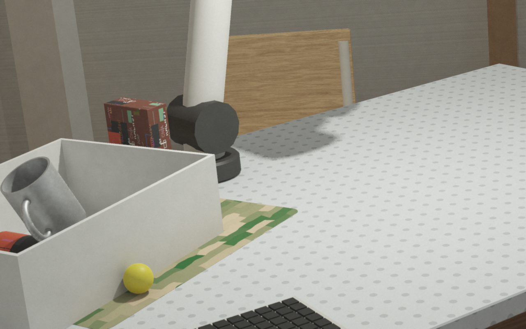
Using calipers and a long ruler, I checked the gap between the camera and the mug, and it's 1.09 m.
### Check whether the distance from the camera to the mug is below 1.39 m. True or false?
True.

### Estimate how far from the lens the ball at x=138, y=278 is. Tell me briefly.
In camera coordinates, the ball at x=138, y=278 has a depth of 1.12 m.

